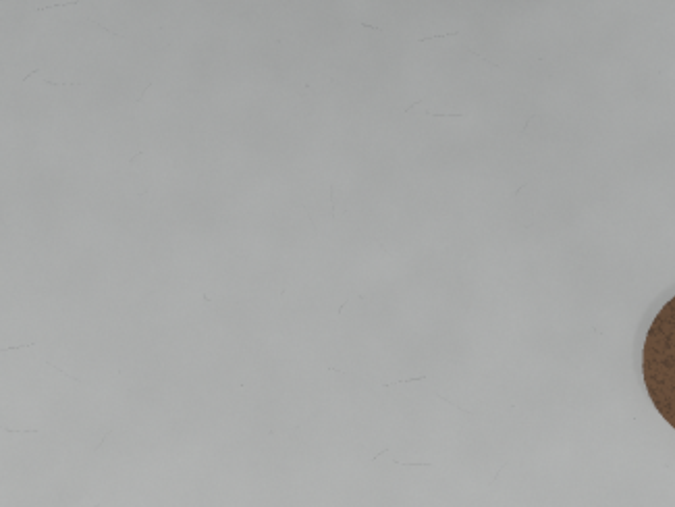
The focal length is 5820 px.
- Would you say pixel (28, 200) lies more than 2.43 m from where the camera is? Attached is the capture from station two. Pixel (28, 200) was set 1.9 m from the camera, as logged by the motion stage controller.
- No.
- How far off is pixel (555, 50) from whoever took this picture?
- About 1.93 m.
